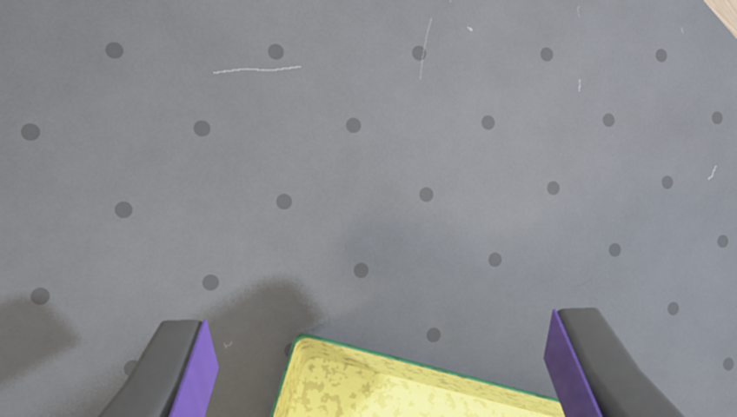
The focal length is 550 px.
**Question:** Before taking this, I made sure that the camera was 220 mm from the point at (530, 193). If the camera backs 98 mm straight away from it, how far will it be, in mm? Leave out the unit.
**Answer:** 318

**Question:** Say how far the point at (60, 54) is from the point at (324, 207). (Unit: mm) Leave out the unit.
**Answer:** 102

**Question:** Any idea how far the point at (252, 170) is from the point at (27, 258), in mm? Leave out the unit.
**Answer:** 78

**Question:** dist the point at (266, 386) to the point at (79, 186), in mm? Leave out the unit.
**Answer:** 94

